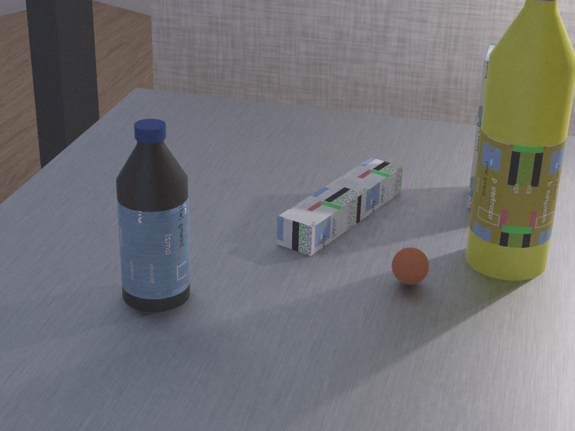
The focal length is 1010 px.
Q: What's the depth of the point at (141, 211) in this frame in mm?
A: About 965 millimeters
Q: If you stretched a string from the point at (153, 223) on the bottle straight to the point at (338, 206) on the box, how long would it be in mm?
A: About 265 millimeters
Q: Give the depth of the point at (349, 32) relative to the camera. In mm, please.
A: About 1591 millimeters
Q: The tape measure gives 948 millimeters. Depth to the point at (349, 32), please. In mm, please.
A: 948 millimeters
